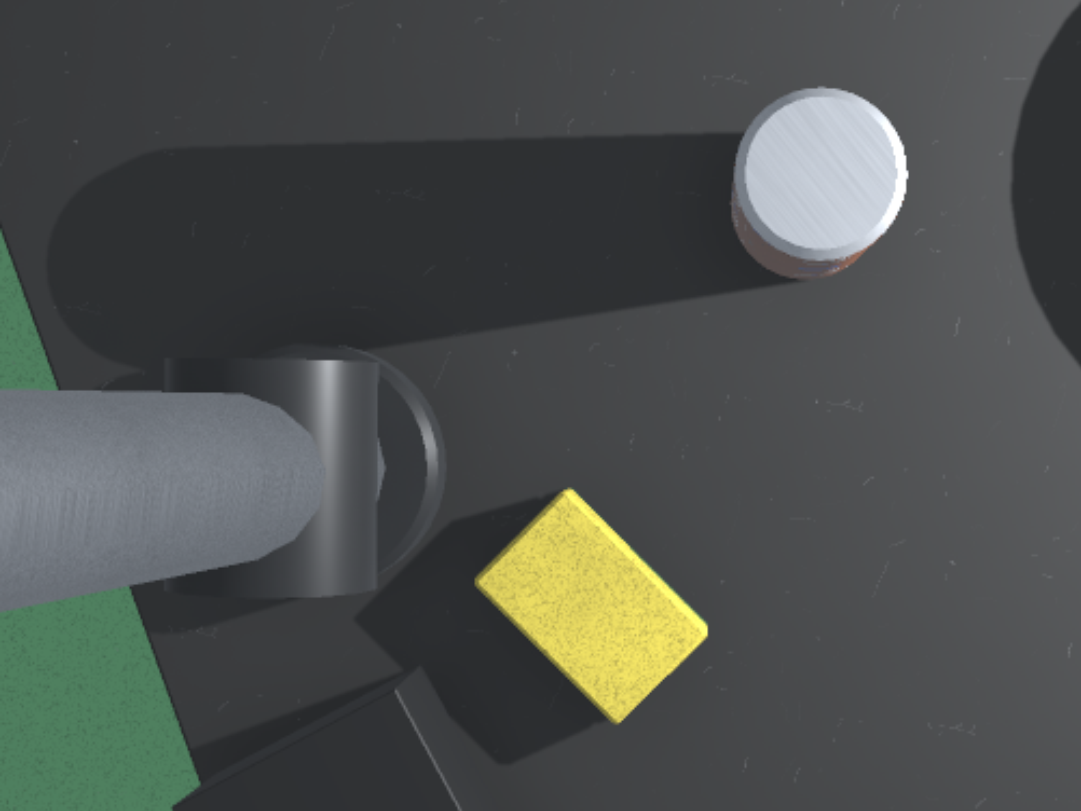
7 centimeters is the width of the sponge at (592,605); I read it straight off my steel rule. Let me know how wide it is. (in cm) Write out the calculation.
Real size ≈ 7.0 cm (your figure)
Answer: 7.0 cm
